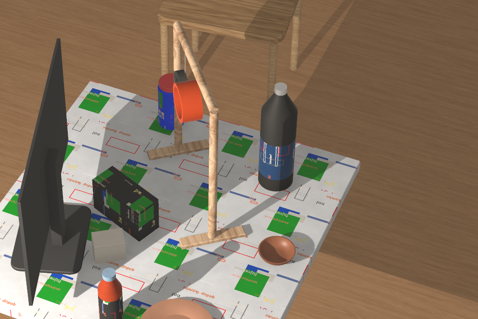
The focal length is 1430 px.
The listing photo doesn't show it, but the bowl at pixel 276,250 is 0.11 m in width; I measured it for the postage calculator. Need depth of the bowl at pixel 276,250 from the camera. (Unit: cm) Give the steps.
Actual span = 11.0 cm (from the question)
Edges: (258, 250), (295, 250)
Apparent span = 295 - 258 = 37 px
Depth = focal length * actual span / apparent span = 1430 * 11.0 / 37 = 425.1 cm
